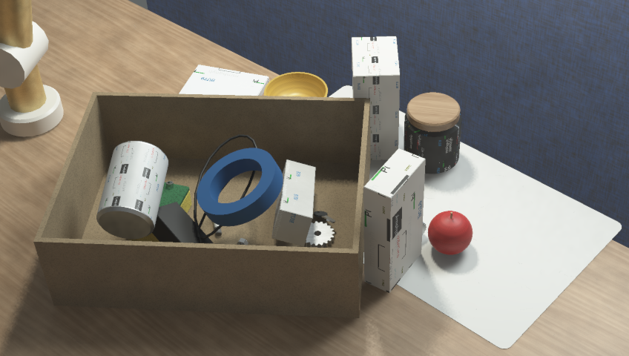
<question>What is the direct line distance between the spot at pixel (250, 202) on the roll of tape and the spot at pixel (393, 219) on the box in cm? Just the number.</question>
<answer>18</answer>
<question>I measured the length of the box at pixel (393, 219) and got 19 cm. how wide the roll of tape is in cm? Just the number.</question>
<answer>11</answer>
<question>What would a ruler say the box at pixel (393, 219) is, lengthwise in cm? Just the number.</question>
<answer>19</answer>
